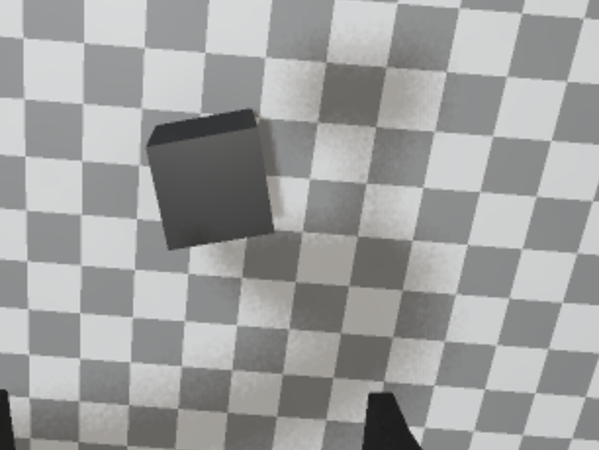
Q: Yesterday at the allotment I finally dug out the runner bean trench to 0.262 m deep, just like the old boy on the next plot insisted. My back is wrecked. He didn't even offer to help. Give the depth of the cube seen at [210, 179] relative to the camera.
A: 0.296 m.
